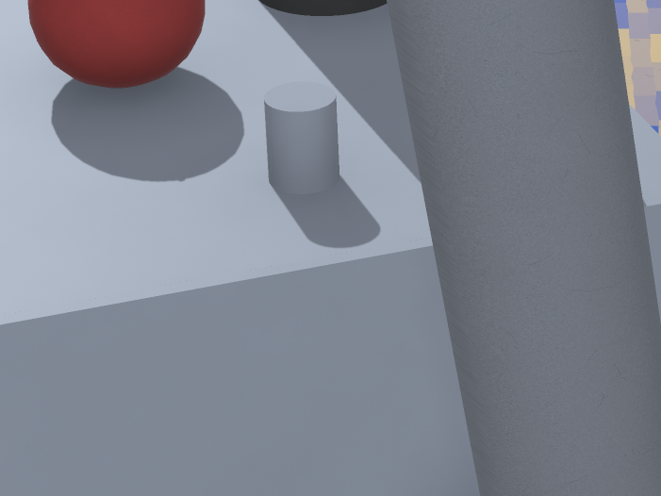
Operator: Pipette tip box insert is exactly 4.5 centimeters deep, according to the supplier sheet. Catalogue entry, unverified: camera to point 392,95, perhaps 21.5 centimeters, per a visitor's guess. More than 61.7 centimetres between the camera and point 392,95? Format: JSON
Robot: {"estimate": true}
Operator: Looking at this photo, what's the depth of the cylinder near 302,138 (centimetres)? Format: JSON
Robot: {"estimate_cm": 96.2}
